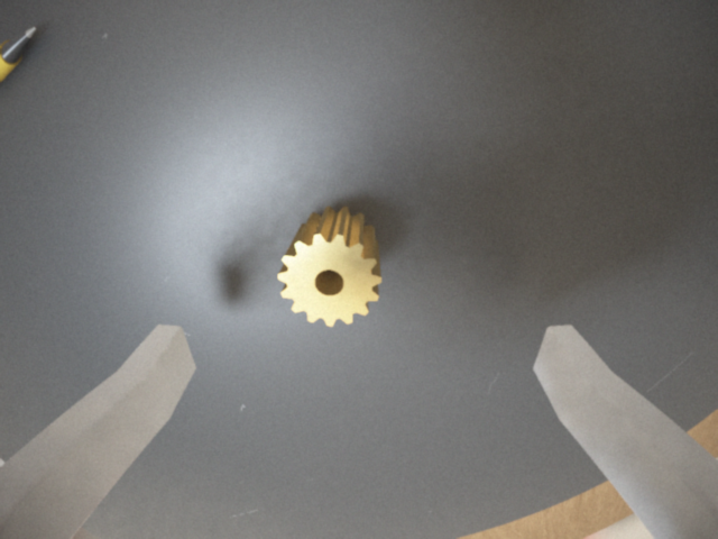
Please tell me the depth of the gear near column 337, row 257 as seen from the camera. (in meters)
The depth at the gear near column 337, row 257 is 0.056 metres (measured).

Using the given value, 0.056 metres.

